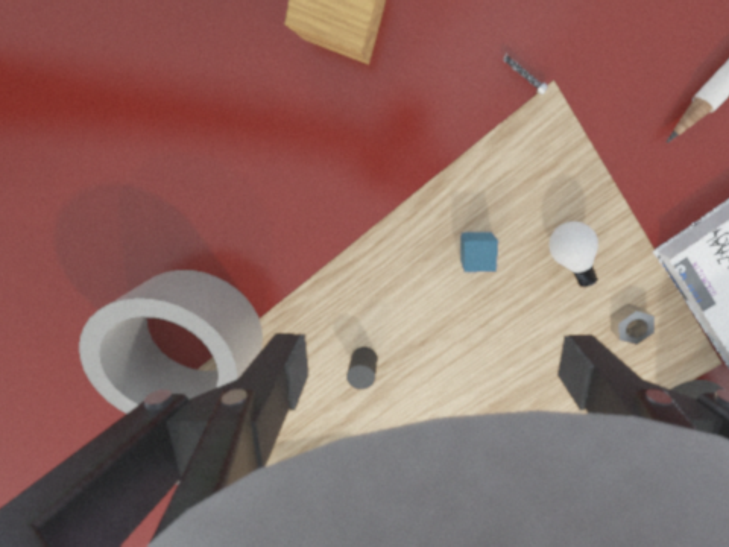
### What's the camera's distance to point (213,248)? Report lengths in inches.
11.3 inches

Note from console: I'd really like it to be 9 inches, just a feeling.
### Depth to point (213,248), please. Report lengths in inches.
11.3 inches

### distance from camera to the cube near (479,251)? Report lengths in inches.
9.5 inches

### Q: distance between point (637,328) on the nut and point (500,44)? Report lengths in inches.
8.9 inches

